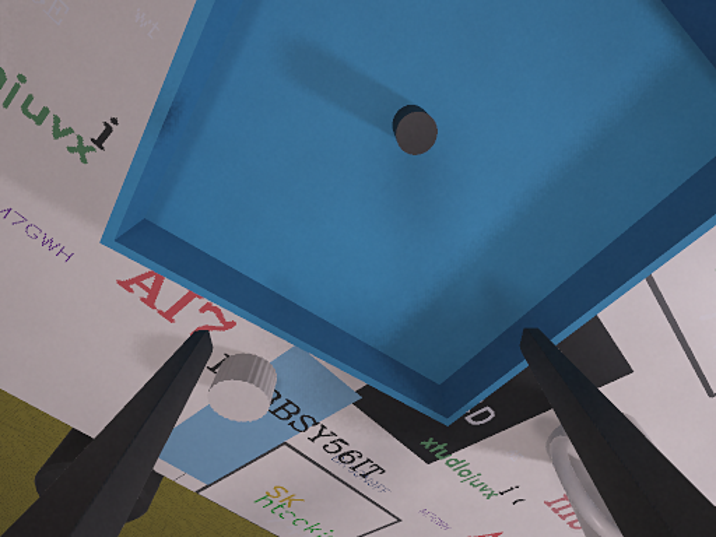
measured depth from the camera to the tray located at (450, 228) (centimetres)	19
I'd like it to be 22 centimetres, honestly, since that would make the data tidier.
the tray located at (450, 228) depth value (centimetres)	19
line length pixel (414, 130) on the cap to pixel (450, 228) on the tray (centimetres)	6
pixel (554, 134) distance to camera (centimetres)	17
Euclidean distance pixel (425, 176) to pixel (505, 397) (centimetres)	17
